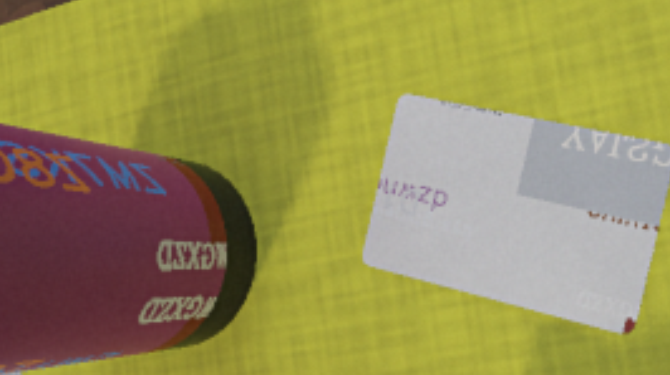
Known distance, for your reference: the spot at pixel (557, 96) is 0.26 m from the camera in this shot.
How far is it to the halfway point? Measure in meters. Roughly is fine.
0.13 m.
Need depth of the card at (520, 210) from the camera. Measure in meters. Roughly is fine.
Around 0.26 m.
